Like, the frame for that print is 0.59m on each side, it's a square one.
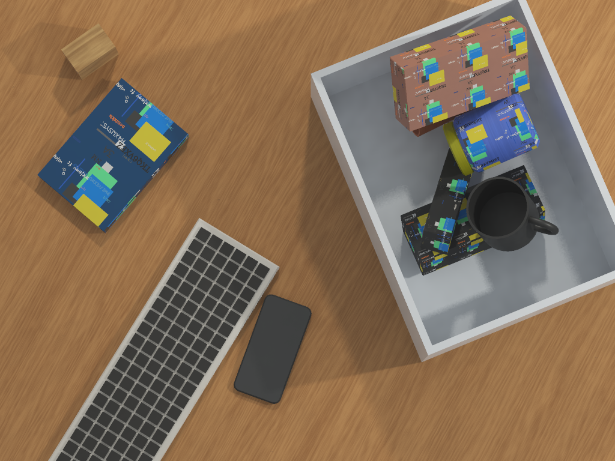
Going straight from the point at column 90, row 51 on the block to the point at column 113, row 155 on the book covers 0.15m.
